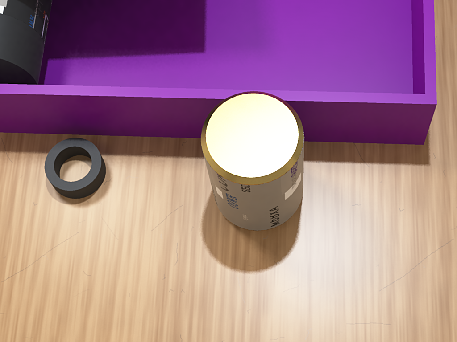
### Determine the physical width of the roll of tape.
Around 0.05 m across.

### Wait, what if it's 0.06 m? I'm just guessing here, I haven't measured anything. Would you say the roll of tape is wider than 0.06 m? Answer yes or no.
No.

